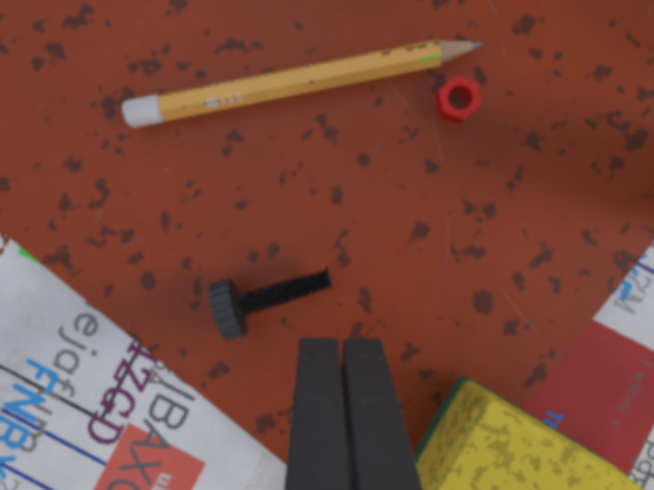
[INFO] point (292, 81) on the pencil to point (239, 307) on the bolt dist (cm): 7.5
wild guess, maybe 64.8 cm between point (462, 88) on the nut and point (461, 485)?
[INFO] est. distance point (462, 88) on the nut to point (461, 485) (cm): 12.3
